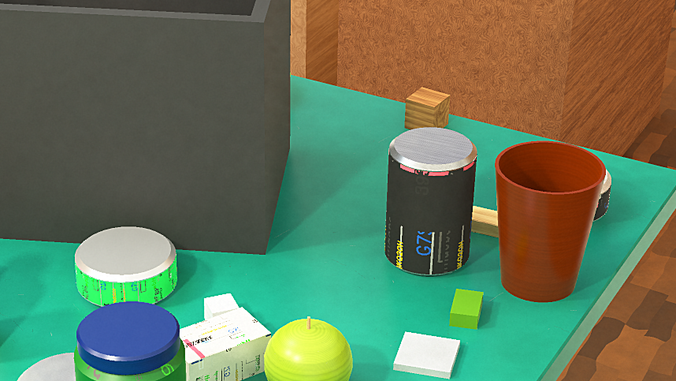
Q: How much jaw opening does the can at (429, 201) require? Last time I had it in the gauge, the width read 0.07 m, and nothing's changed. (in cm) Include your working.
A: True span ~ 7.0 cm (given)
Answer: 7.0 cm
